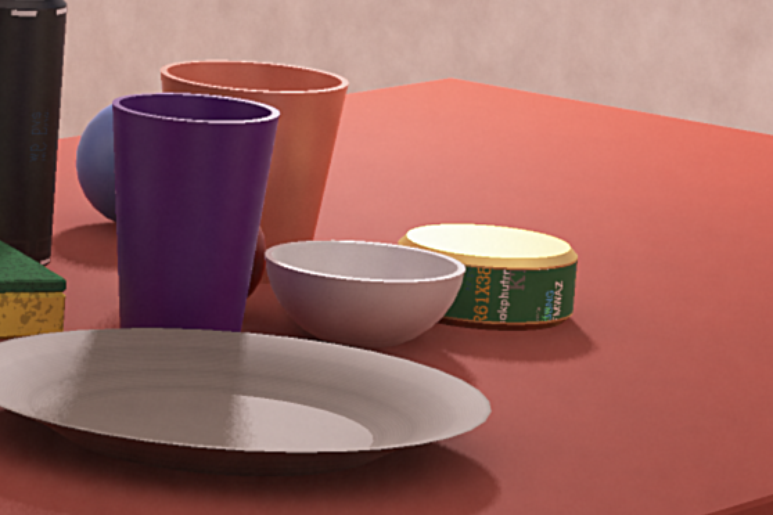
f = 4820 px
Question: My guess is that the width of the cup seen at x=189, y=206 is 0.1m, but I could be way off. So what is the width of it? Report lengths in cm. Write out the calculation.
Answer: Distance from the camera ≈ 213.3 cm
Edges: (117, 209), (260, 214)
Size in the image = √((260 - 117)² + (214 - 209)²) = 143 px
True size = distance from the camera · size in the image / focal length = 213.3 · 143 / 4820 = 6.3 cm
